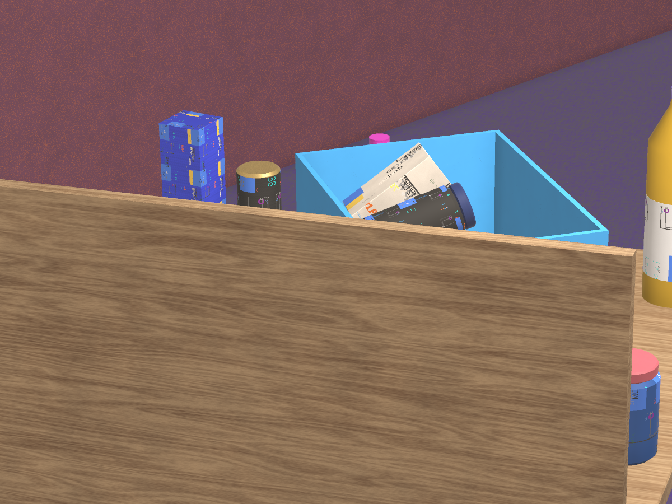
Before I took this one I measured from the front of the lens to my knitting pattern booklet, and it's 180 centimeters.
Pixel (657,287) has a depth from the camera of 303 centimeters.
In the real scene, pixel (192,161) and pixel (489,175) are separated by 44 centimeters, point to point.
